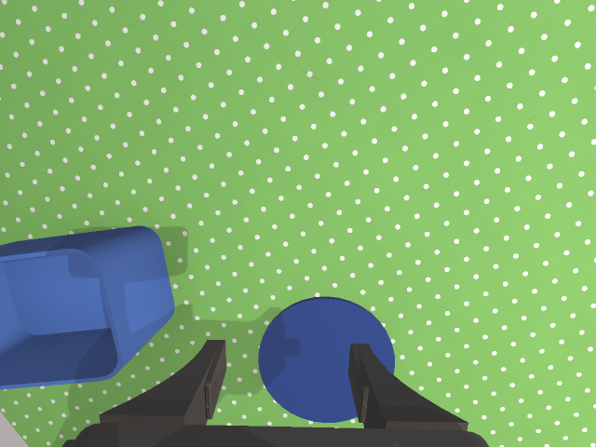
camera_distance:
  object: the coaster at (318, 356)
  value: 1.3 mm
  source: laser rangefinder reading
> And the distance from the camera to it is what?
It looks closer to 245 mm, so I'd double-check that 1.3 mm.
